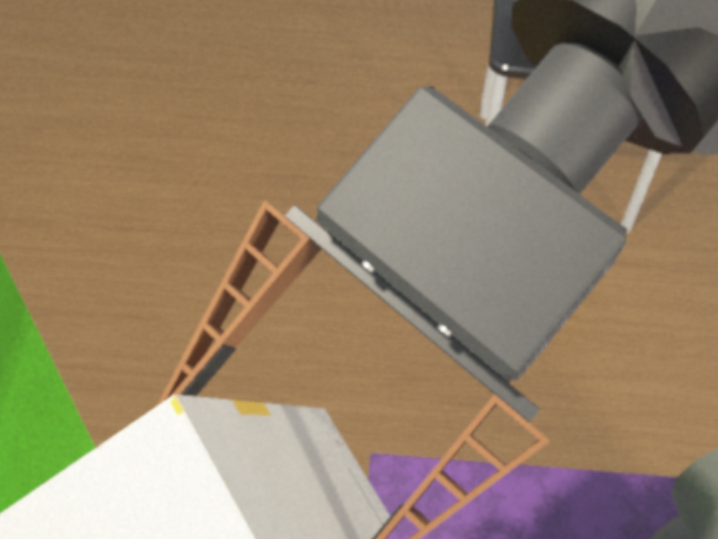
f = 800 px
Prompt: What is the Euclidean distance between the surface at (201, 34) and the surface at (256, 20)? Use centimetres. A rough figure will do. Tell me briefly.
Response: Around 18 centimeters.

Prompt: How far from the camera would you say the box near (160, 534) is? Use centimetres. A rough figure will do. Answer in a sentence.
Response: The box near (160, 534) sits about 20 centimeters away.

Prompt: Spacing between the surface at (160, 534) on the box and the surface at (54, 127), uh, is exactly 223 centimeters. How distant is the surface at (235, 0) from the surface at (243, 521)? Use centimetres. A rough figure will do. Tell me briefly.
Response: Straight line: 266 centimeters.

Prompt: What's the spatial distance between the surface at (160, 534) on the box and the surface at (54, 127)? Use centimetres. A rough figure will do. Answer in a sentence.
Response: I get 223 centimeters.

